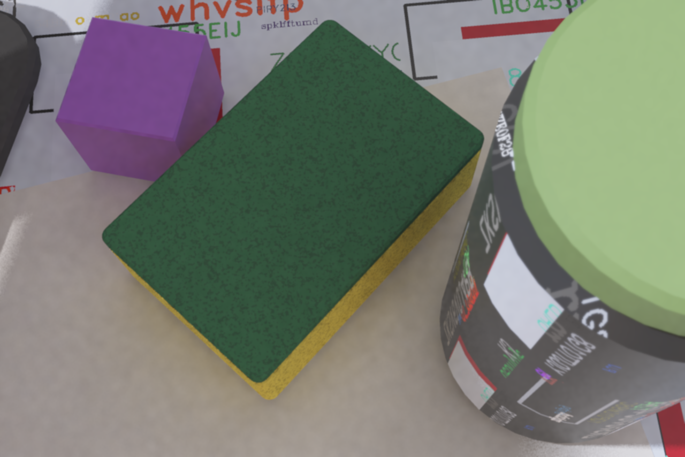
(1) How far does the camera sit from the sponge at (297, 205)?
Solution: Somewhere near 27.4 centimeters.
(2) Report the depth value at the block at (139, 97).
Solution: Its depth is about 28.6 centimeters.
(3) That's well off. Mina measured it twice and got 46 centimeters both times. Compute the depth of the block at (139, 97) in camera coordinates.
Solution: According to the information above, 46 centimeters.
